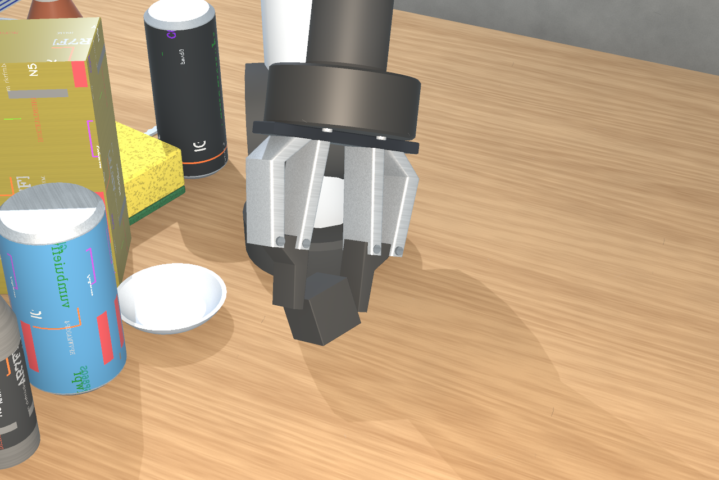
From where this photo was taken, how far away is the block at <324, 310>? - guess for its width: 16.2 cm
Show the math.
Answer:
Real size ≈ 3.4 cm
Edges: (288, 319), (353, 298)
Size in pixels = √((353 − 288)² + (319 − 298)²) = 68 px
Focal length ≈ 1440 px
Distance = focal length × real size ÷ size in pixels = 1440 × 3.4 ÷ 68 = 72.0 cm
